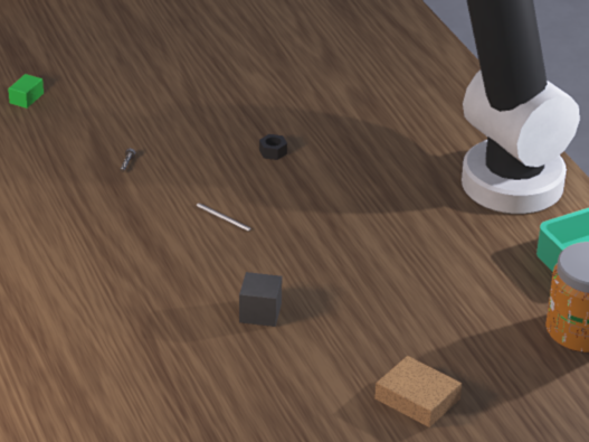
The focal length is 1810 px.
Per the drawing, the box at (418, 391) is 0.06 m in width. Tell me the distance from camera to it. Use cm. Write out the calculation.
Actual span ≈ 6.0 cm, as given
Edge pixels: (385, 374), (450, 407)
Span in the image = √((450 - 385)² + (407 - 374)²) = 73 px
Depth = focal length · actual span / span in the image = 1810 · 6.0 / 73 = 148.8 cm
